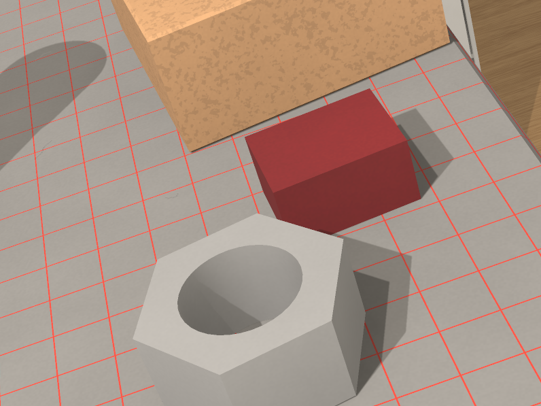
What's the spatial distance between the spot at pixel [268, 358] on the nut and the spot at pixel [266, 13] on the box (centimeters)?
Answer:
11 cm
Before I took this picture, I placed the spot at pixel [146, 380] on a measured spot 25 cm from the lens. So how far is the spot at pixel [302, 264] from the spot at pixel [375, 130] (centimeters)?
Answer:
5 cm
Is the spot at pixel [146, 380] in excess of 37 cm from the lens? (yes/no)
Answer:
No
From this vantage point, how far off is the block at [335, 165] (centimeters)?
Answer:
26 cm
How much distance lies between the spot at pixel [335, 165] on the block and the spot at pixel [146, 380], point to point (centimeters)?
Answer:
6 cm
